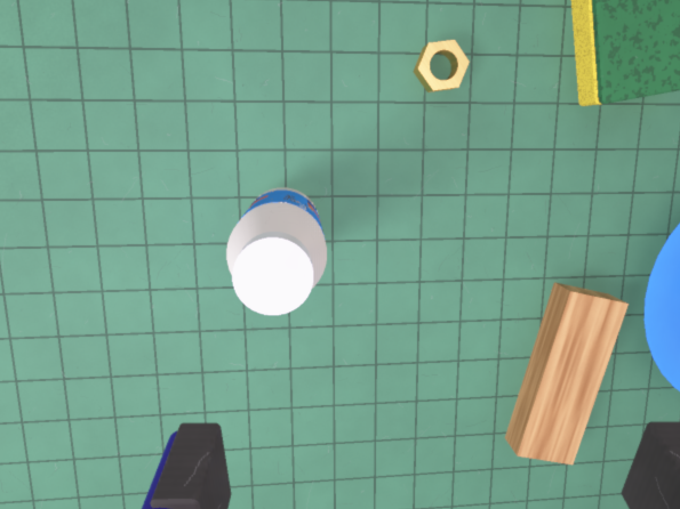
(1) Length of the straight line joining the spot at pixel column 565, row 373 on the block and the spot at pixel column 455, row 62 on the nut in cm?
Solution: 20.6
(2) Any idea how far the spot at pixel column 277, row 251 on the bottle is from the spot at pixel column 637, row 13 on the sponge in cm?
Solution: 24.1
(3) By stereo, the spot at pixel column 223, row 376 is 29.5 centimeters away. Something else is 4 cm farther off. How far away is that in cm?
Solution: 33.5
